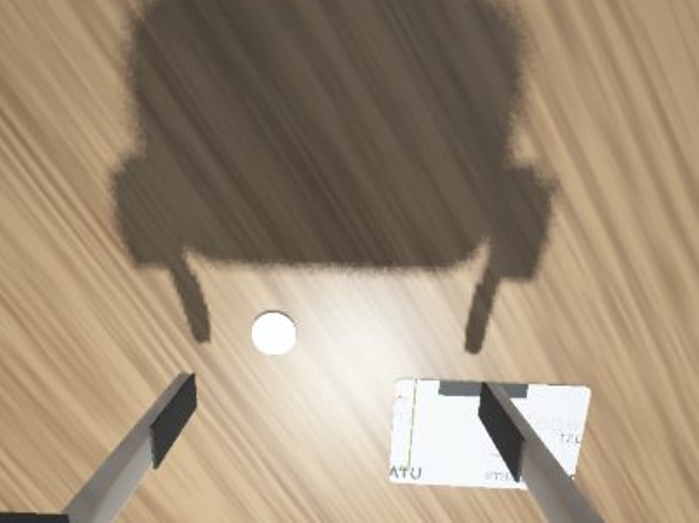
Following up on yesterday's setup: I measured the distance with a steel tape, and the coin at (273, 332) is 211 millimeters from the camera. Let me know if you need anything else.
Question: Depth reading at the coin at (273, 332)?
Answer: 211 millimeters.

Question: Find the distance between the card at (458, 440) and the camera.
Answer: 221 millimeters.

